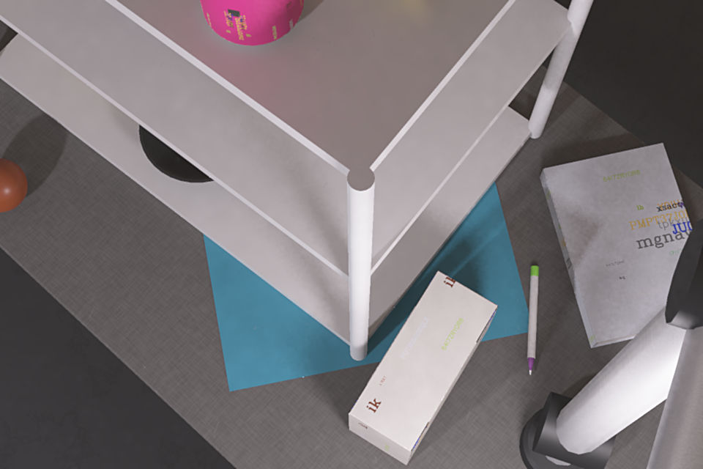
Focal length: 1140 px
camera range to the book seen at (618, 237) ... 1.178 m.
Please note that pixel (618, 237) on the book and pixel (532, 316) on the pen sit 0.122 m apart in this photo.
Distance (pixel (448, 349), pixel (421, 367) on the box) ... 0.031 m.
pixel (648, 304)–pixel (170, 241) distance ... 0.501 m.
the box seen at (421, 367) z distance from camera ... 1.06 m.
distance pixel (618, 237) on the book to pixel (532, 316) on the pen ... 0.122 m.
